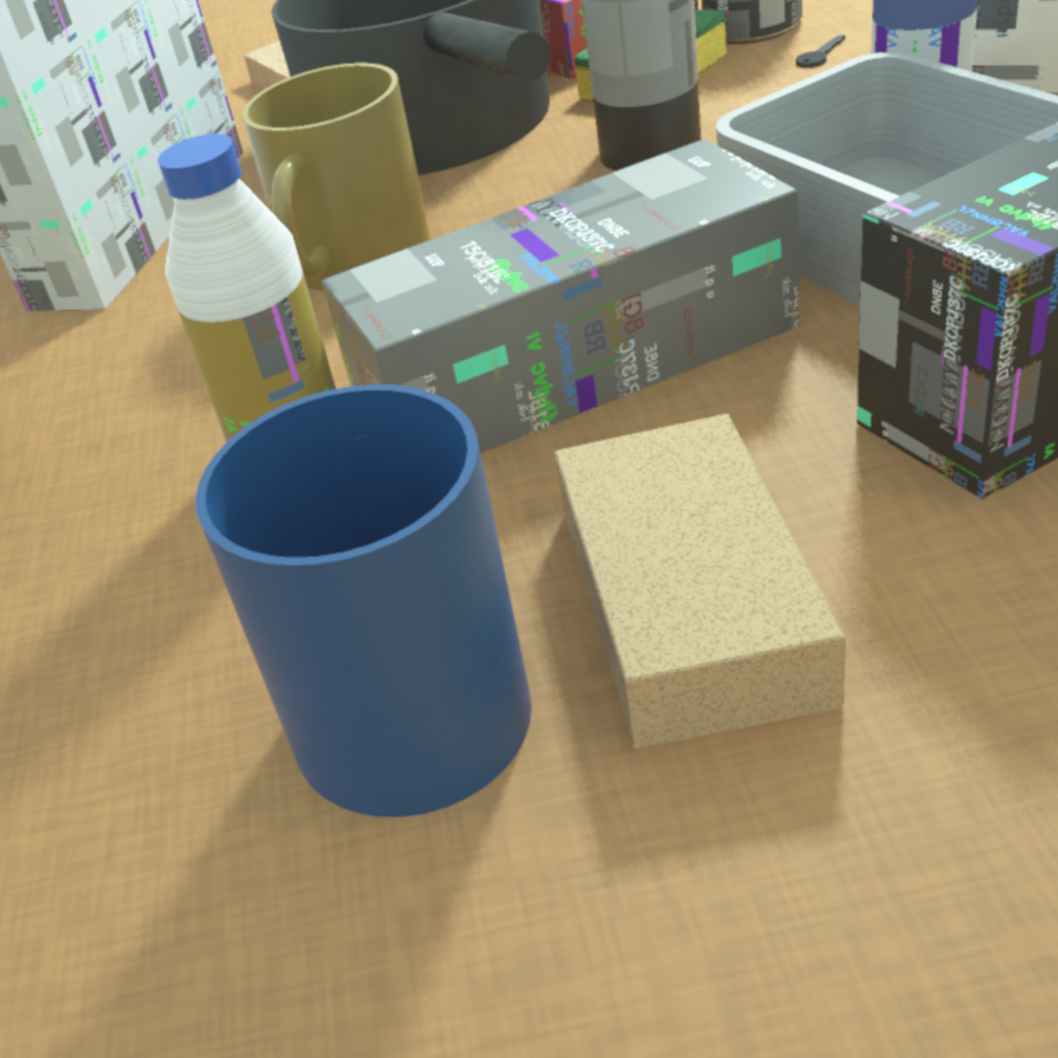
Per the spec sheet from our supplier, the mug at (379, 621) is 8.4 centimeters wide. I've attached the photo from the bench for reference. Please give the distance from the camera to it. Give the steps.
True span ≈ 8.4 cm (your figure)
Edges: (253, 651), (500, 552)
Apparent span = √((500 − 253)² + (651 − 552)²) = 266 px
Focal length ≈ 1240 px
Depth = focal length × true span / apparent span = 1240 × 8.4 / 266 = 39.2 cm
